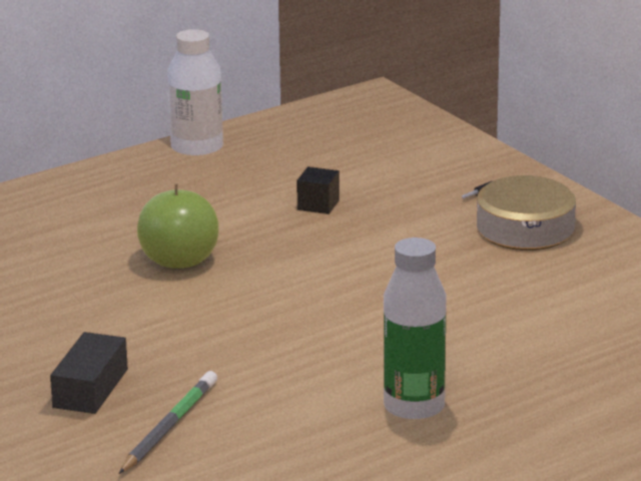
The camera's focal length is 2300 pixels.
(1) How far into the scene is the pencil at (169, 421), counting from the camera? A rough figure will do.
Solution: 171 centimetres
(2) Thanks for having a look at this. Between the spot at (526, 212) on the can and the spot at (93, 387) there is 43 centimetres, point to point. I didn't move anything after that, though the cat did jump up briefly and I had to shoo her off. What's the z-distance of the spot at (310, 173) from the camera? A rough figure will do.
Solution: 202 centimetres
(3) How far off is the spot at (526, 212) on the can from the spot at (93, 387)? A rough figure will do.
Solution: 43 centimetres
